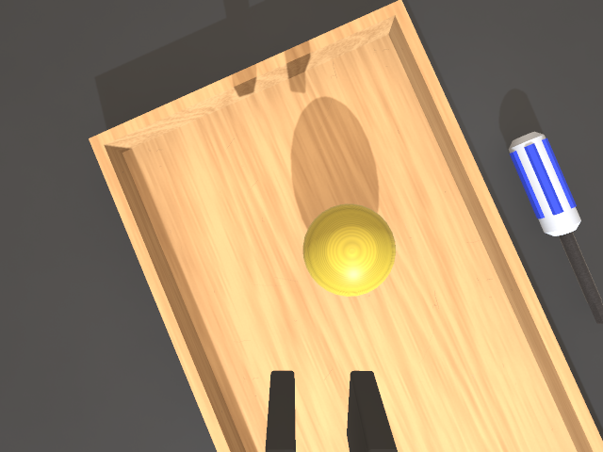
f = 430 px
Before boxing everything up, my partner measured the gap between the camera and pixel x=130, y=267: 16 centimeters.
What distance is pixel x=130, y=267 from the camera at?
16 centimeters.
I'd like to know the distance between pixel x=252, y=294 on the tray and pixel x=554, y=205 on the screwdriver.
10.7 centimeters.
